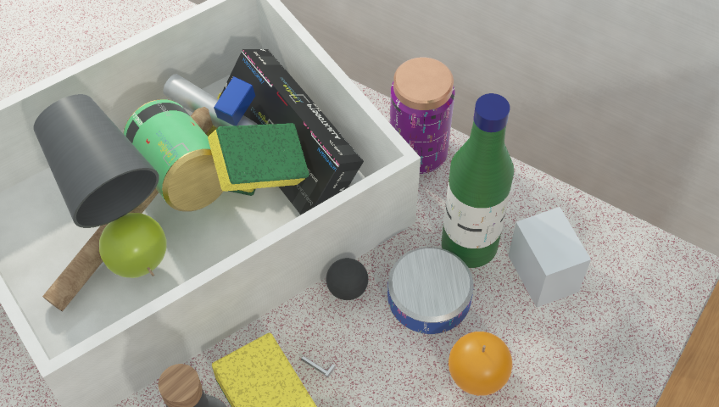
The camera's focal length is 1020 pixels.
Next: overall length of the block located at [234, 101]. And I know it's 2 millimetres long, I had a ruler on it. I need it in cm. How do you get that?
2 millimetres can't be right, so I'll go by the picture.
Distance from the camera ≈ 107.0 cm
Edges: (222, 119), (246, 82)
Size in the image = √((246 − 222)² + (119 − 82)²) = 44 px
True size = distance from the camera × size in the image ÷ focal length = 107.0 × 44 ÷ 1020 = 4.6 cm
